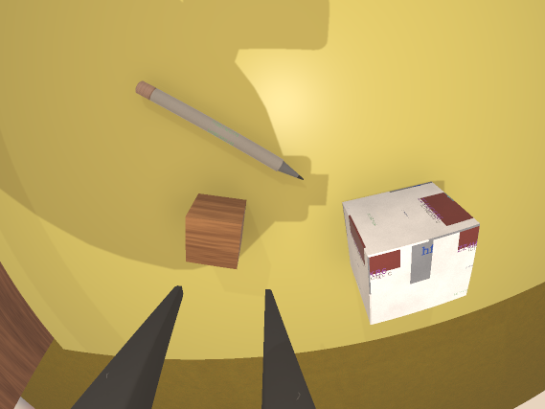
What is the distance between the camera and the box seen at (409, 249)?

About 14.6 cm.

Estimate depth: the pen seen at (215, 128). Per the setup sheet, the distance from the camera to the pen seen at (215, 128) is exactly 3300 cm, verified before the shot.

3300 cm can't be right. It looks like about 17.7 cm.

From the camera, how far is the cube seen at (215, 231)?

It's 17.9 cm away.

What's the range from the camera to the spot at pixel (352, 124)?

It's 18.5 cm away.

